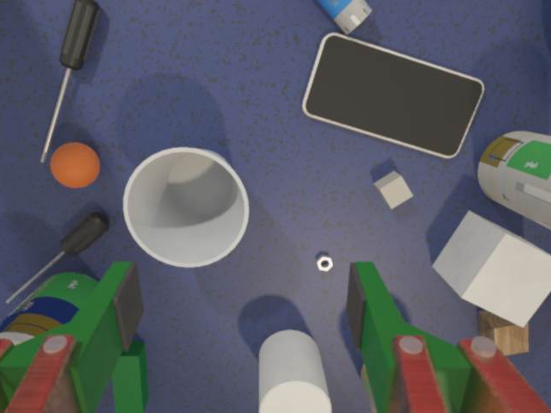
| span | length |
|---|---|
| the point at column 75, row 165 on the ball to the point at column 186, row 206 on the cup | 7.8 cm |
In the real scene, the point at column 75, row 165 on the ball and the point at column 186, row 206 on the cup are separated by 7.8 cm, point to point.
